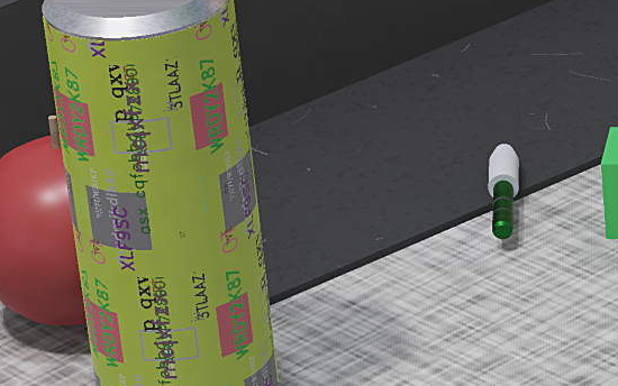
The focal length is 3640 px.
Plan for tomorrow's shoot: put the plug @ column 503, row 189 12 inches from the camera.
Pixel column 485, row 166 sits 46.4 inches from the camera.
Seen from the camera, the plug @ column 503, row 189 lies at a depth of 45.1 inches.
